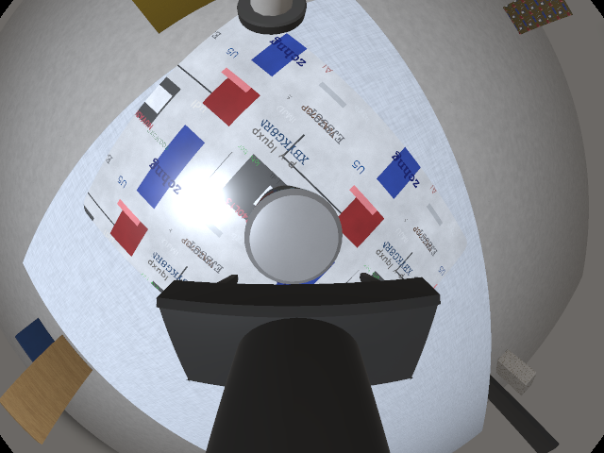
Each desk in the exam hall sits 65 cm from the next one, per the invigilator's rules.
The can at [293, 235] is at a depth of 15 cm.
